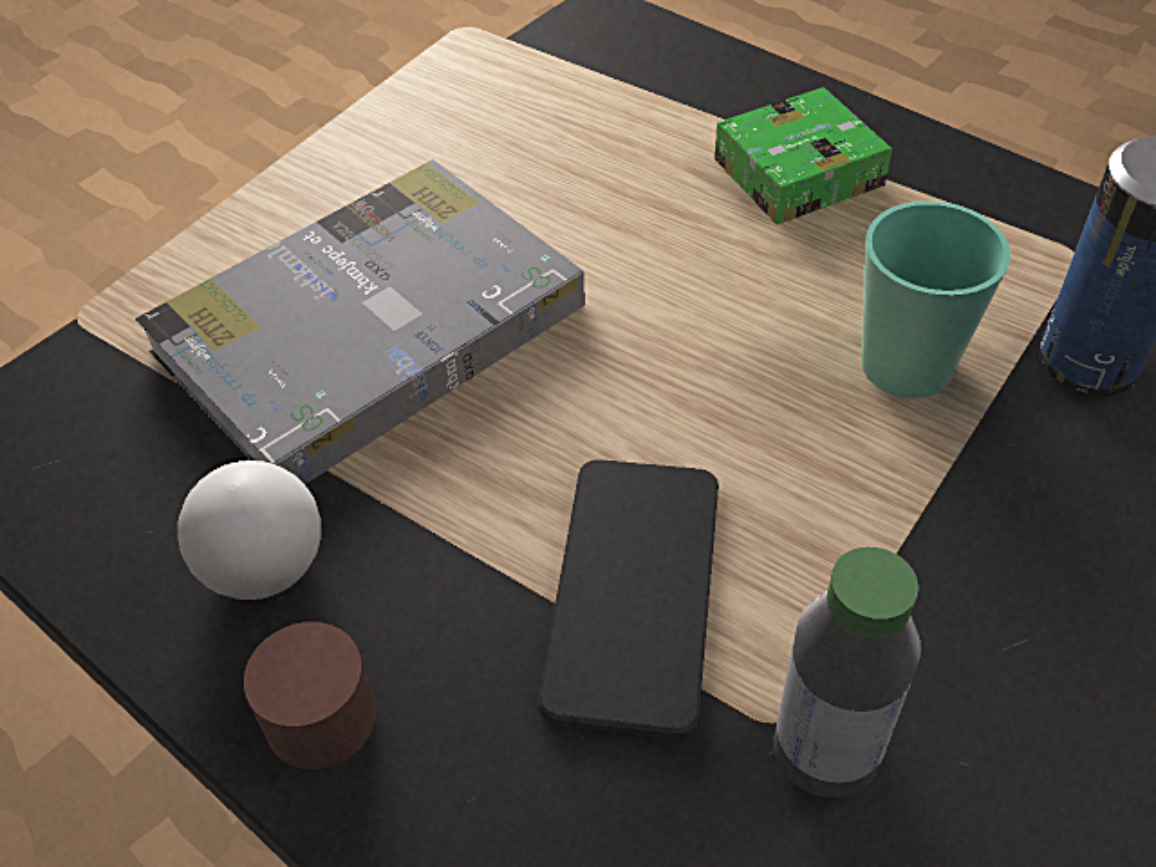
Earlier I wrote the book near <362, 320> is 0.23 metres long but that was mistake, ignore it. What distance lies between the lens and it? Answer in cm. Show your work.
Physical span ≈ 20.7 cm
Opposite edges: (204, 411), (509, 216)
Span in the image = √((509 - 204)² + (411 - 216)²) = 362 px
Focal length ≈ 1210 px
Depth = focal length × physical span / span in the image = 1210 × 20.7 / 362 = 69.2 cm
